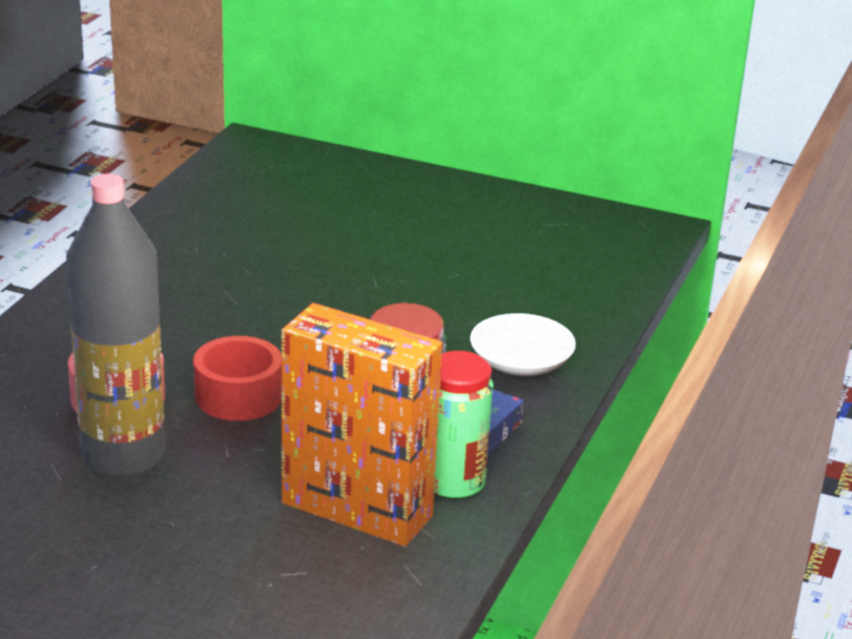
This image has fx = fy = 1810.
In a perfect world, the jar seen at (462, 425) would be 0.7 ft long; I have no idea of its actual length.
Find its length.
around 0.5 ft

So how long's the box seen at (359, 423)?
around 0.7 ft

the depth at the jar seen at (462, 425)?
around 5.8 ft

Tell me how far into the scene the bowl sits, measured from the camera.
around 6.8 ft

